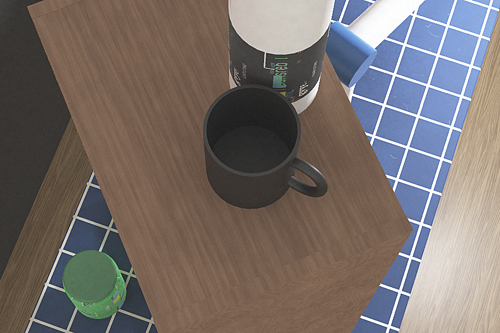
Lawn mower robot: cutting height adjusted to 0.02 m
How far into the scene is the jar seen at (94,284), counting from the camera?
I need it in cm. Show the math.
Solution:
Actual span: about 8.1 cm
Endpoints: (69, 296), (119, 271)
Apparent span = sqrt((119 - 69)^2 + (296 - 271)^2) = 56 px
Focal length: about 1090 px
Distance from the camera = focal length * actual span / apparent span = 1090 * 8.1 / 56 = 157.7 cm
